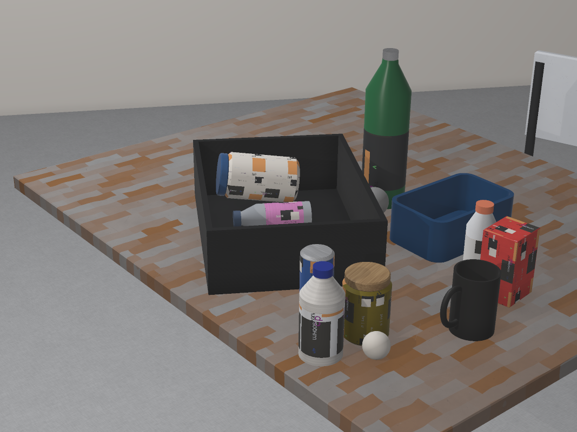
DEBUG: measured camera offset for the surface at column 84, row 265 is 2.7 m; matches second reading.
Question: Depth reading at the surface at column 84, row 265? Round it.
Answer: 2.7 m

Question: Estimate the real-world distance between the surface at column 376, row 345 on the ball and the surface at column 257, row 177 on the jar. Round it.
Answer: 0.4 m

